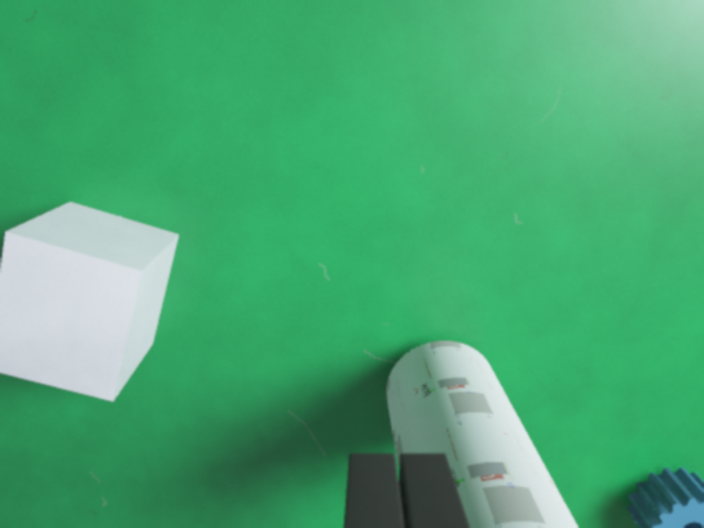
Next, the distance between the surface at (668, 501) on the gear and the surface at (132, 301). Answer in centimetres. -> About 27.4 cm apart.
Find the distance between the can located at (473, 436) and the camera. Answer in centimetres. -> 18.4 cm or so.
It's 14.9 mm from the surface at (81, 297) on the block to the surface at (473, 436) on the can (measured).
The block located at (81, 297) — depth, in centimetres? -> Maybe 19.3 cm.
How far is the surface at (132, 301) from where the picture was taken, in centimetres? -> Its depth is about 19.4 cm.
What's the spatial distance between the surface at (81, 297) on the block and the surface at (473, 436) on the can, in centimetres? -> About 14.9 cm, going by the photo. Is 14.9 mm a typo?
